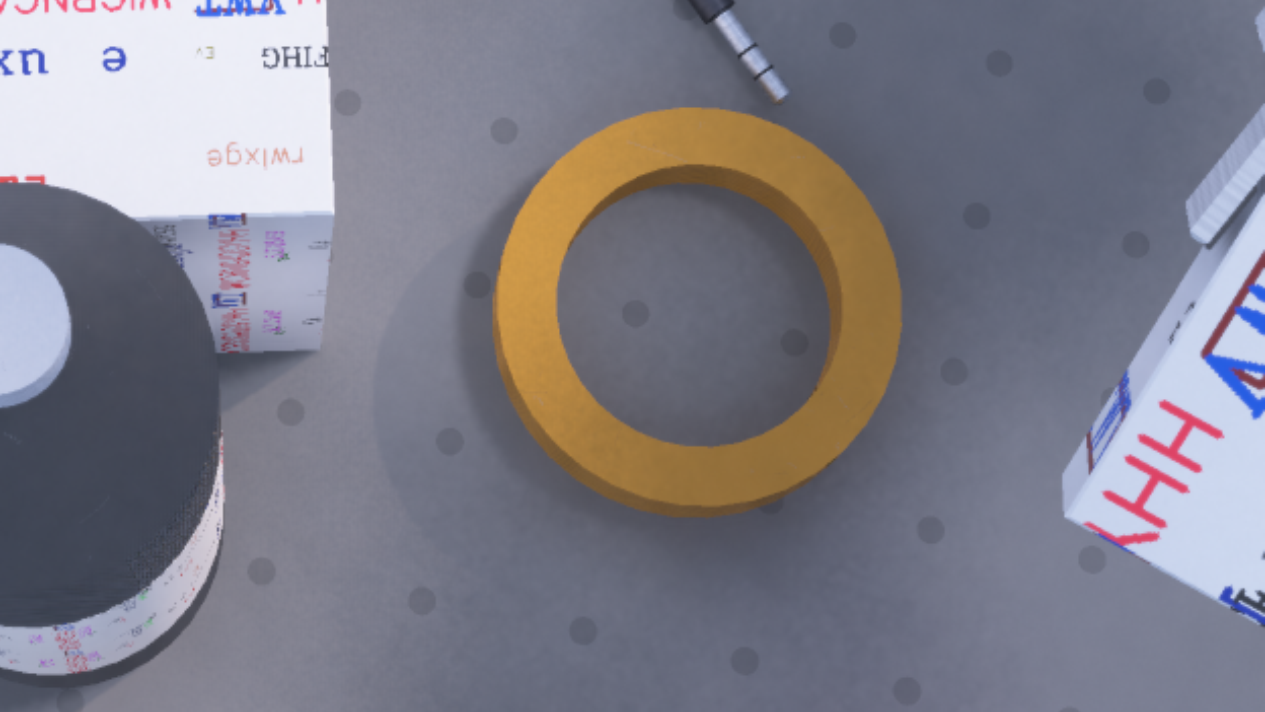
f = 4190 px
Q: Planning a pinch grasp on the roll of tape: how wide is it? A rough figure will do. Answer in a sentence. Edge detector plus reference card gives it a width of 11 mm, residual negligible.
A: That 11 mm doesn't fit this picture. I'd estimate 11 cm.
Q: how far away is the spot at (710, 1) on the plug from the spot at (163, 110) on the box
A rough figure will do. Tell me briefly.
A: Just about 24 cm.
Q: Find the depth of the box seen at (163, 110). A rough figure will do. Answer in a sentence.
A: The camera is 96 cm from the box seen at (163, 110).
